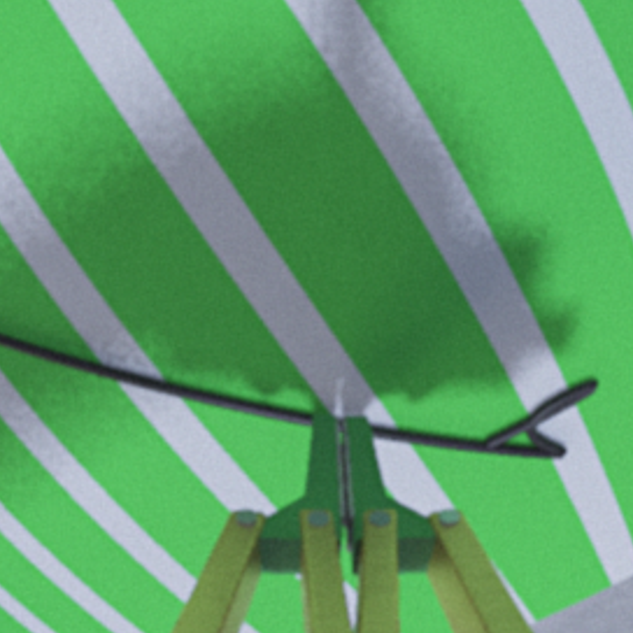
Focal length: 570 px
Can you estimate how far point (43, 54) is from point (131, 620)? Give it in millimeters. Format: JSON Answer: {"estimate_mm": 231}
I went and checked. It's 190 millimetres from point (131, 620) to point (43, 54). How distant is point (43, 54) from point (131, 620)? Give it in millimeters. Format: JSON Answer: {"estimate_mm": 190}
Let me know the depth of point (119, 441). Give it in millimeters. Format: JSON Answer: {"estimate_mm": 150}
